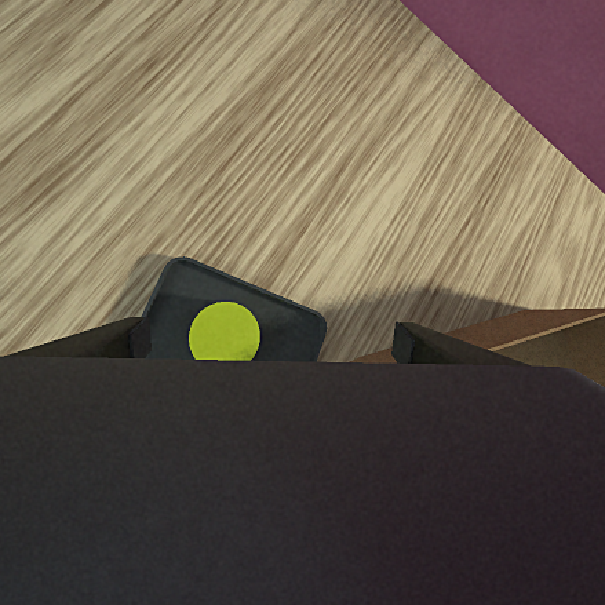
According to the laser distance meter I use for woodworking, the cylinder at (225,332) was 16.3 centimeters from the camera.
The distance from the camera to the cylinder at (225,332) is 16.3 centimeters.
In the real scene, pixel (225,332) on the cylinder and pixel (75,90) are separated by 15.7 centimeters, point to point.
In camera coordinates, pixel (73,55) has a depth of 16 centimeters.
